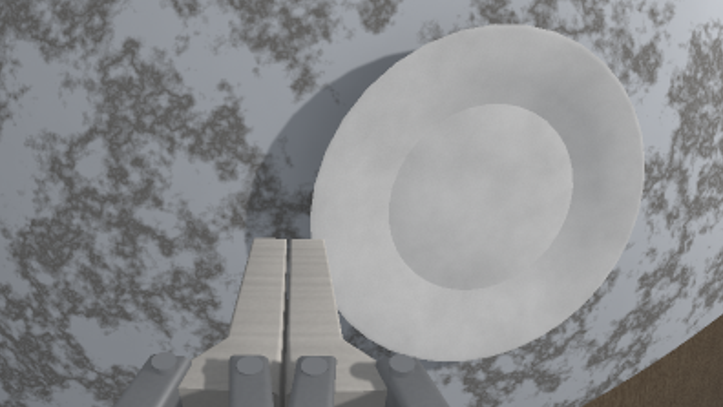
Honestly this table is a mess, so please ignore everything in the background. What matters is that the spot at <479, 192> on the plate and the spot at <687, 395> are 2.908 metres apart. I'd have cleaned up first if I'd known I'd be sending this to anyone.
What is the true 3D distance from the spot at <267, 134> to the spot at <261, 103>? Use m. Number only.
0.022
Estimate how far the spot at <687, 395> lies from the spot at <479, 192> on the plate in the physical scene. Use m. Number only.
2.908
